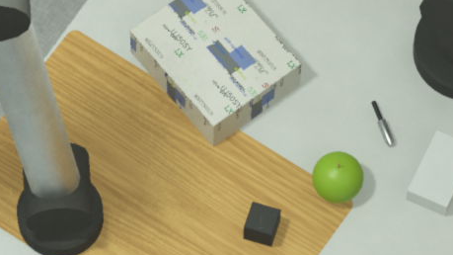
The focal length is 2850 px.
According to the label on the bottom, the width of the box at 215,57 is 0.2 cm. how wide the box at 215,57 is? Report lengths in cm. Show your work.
0.2 cm can't be right, so I'll go by the picture.
Distance from the camera ≈ 364.2 cm
Opposite edges: (169, 4), (262, 111)
Span in pixels = sqrt((262 - 169)^2 + (111 - 4)^2) = 142 px
Real span = distance from the camera * span in pixels / focal length = 364.2 * 142 / 2850 = 18.1 cm
